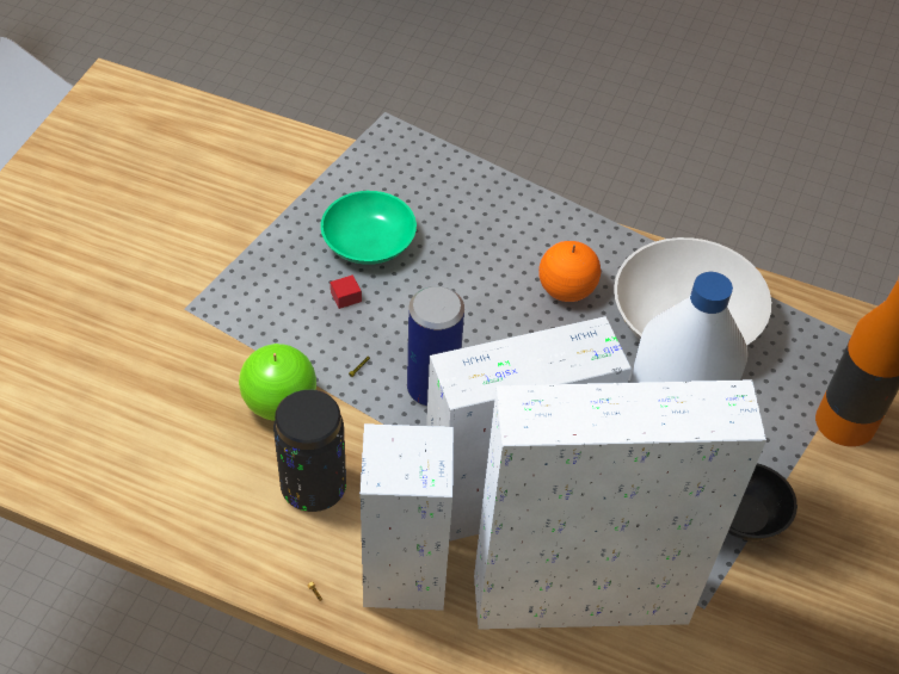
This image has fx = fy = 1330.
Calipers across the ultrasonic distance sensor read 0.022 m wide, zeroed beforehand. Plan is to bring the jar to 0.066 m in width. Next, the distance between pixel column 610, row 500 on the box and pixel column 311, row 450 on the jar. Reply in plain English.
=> The Euclidean distance from pixel column 610, row 500 on the box to pixel column 311, row 450 on the jar measures 0.295 m.
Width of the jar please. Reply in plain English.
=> Edge to edge, the jar spans 0.062 m.
